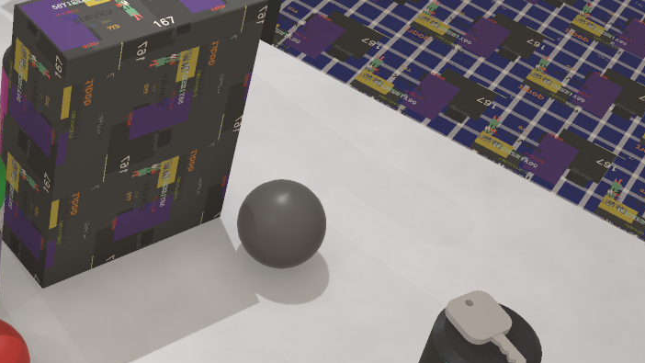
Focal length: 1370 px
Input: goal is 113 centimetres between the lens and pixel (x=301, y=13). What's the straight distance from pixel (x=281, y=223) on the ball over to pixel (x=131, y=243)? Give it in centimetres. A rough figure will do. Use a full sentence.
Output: As the crow flies, pixel (x=281, y=223) on the ball to pixel (x=131, y=243) is 11 centimetres.
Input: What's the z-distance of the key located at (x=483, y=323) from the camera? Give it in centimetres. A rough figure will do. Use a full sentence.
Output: In camera coordinates, the key located at (x=483, y=323) has a depth of 64 centimetres.
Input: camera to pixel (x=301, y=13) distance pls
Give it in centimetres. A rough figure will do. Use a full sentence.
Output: Seen from the camera, pixel (x=301, y=13) lies at a depth of 270 centimetres.
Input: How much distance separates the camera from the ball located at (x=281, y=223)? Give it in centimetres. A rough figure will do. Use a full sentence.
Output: Measured from the camera, the ball located at (x=281, y=223) is 100 centimetres away.
